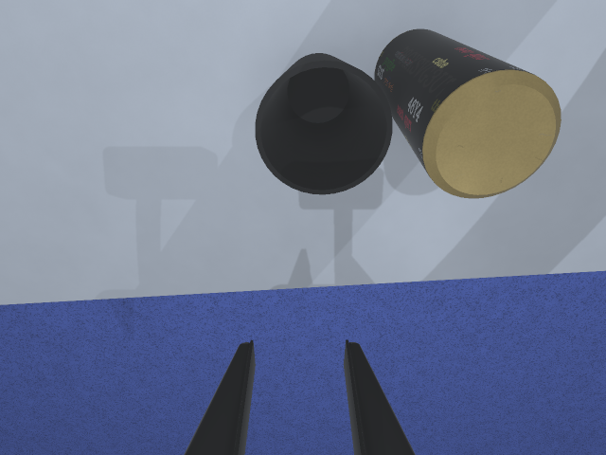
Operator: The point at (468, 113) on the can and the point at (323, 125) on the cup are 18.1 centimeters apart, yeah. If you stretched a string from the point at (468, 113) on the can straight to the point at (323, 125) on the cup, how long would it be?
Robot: That's given as 18.1 centimeters.
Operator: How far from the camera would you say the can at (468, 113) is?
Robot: It's 17.9 centimeters away.
